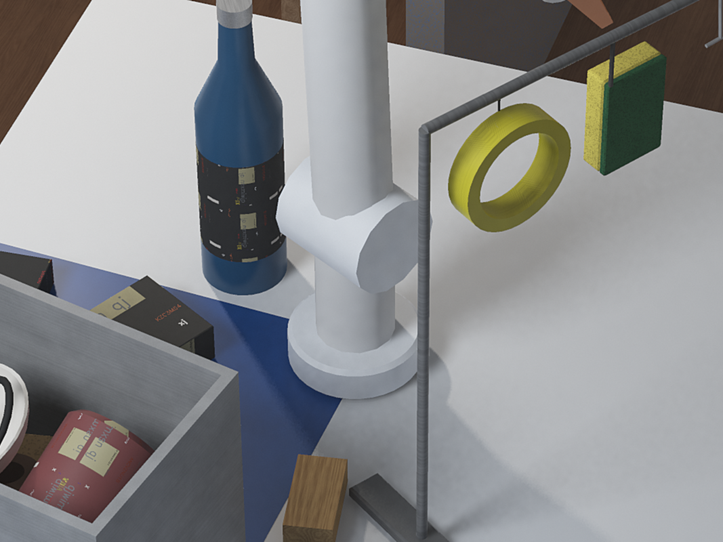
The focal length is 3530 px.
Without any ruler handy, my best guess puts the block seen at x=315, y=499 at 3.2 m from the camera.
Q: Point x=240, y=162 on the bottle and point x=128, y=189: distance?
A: 0.24 m
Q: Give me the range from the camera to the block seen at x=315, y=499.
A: 2.9 m
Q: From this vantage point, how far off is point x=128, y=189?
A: 3.22 m
